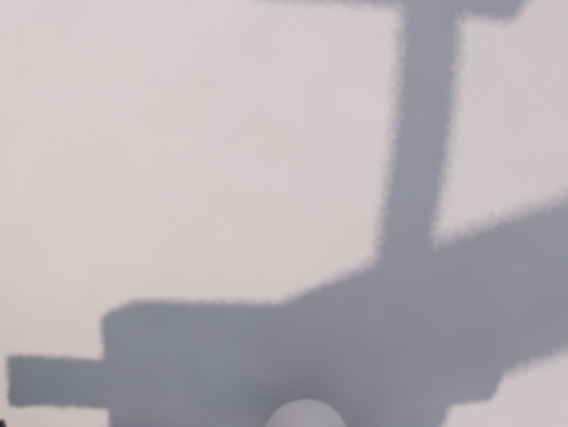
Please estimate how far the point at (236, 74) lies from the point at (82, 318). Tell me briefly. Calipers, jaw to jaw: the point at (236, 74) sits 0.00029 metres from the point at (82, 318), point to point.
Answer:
Roughly 0.07 metres. The 0.00029 metres figure must have the wrong number or unit.
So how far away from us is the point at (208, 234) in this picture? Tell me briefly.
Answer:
It's roughly 0.13 metres from the lens.
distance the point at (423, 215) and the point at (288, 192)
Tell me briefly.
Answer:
0.04 metres
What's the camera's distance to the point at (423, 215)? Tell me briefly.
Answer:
0.13 metres or so.
